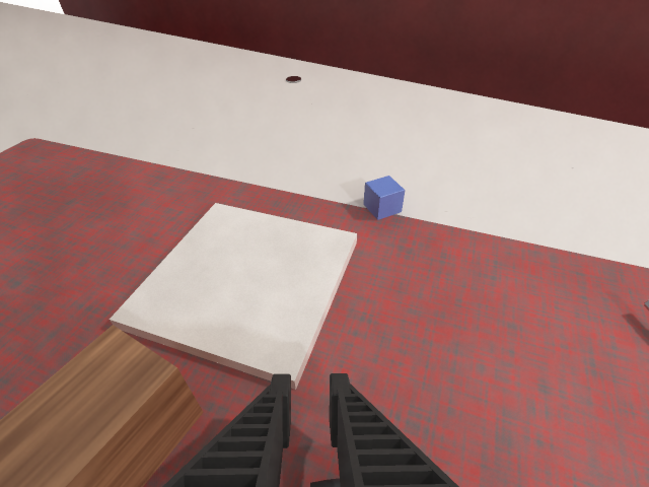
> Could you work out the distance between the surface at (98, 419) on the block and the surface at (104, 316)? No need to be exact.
approx 9 centimetres
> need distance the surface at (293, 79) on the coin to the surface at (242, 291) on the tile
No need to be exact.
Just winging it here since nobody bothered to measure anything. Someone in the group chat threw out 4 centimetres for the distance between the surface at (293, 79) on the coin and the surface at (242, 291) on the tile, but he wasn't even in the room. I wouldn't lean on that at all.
Approximately 34 centimetres.
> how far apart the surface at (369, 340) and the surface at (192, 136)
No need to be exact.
27 centimetres
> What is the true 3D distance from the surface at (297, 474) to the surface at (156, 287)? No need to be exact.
roughly 12 centimetres
